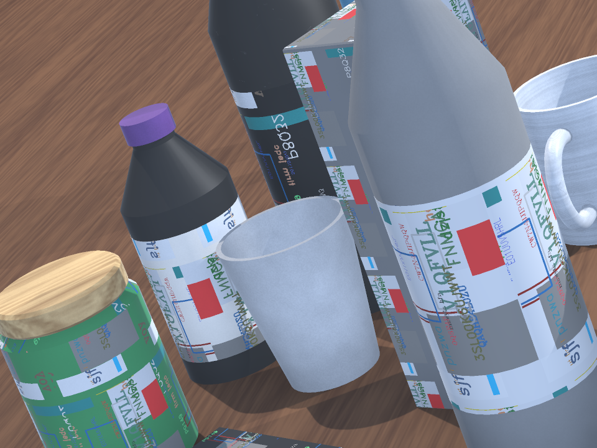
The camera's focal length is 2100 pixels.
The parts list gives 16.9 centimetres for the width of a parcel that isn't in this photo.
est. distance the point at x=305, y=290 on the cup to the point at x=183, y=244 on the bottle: 9.4 centimetres
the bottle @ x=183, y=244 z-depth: 119.4 centimetres
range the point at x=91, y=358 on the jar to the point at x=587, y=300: 27.3 centimetres
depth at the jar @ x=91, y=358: 110 centimetres
